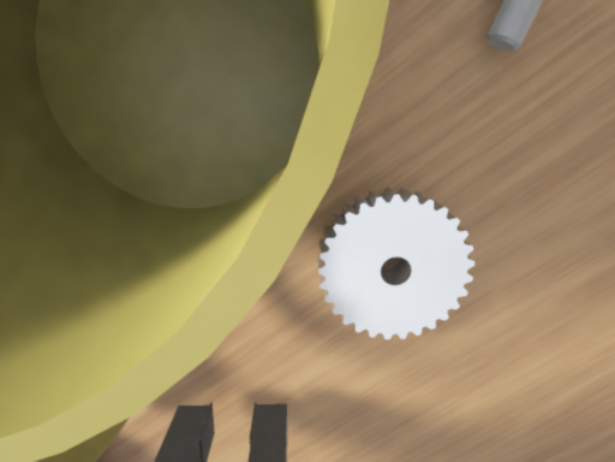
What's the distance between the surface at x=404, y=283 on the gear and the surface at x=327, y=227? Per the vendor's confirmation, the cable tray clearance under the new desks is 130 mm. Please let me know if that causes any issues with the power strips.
31 mm

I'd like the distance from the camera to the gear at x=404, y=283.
117 mm

